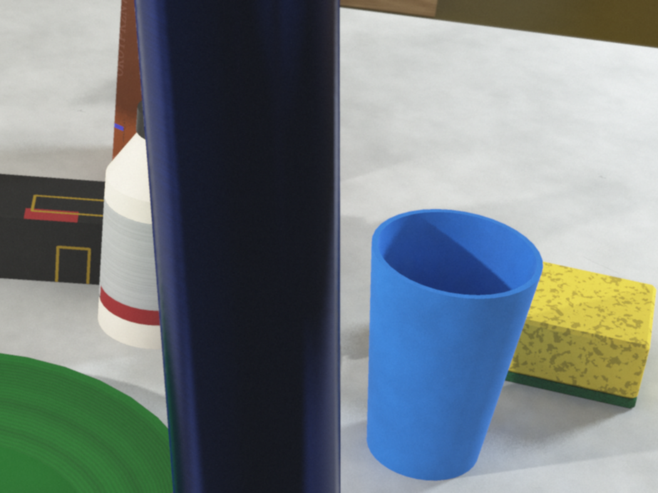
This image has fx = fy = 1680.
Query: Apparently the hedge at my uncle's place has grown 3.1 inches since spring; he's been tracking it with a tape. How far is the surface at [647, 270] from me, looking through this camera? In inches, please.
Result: 40.5 inches
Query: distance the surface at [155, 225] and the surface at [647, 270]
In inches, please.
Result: 25.1 inches
